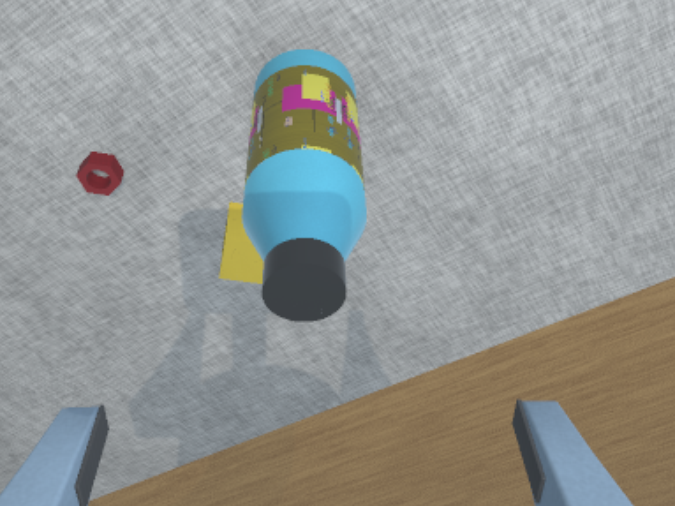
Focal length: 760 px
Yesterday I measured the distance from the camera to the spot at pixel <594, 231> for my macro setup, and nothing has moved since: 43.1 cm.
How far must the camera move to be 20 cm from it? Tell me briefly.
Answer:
That would be 23.1 cm.
